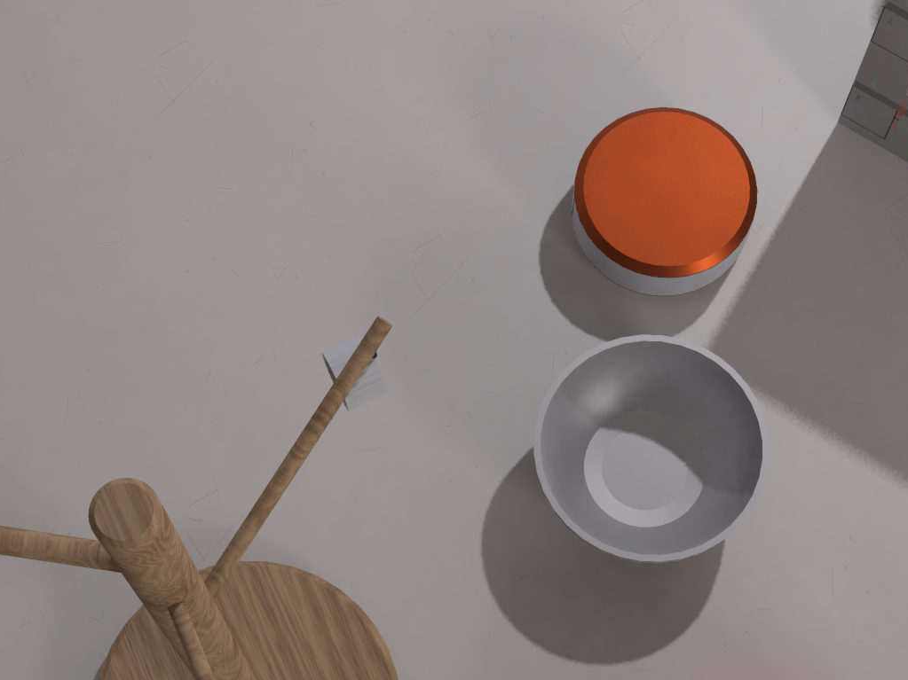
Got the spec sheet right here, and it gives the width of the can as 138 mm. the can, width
138 mm
